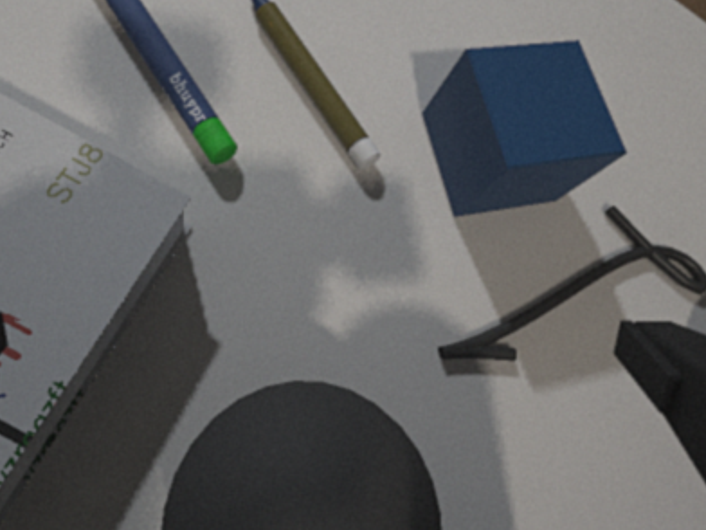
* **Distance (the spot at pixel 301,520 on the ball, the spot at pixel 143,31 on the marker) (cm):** 16.8
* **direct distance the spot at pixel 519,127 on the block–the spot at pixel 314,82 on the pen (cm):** 7.6
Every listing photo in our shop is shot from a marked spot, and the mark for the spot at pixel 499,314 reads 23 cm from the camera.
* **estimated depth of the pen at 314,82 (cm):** 22.7
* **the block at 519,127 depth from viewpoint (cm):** 19.8
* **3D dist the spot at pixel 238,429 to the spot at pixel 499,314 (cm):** 12.1
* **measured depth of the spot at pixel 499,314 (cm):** 23
